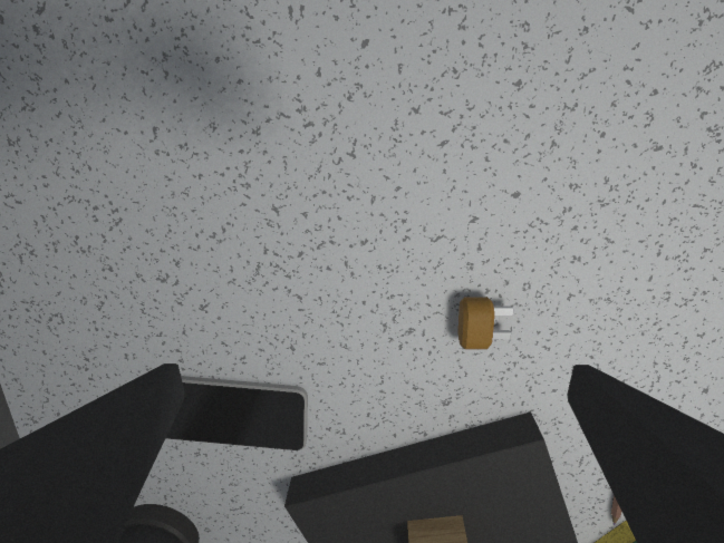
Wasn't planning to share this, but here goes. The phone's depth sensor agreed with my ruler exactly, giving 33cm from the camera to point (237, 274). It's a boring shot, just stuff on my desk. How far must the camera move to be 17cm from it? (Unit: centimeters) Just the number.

16

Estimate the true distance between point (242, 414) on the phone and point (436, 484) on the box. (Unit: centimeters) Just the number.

18.7

